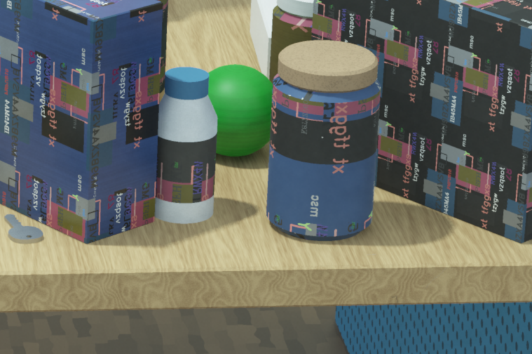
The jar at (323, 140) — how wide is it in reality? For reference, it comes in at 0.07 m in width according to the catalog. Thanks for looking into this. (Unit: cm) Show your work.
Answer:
Real span ≈ 7.0 cm, as given
Answer: 7.0 cm
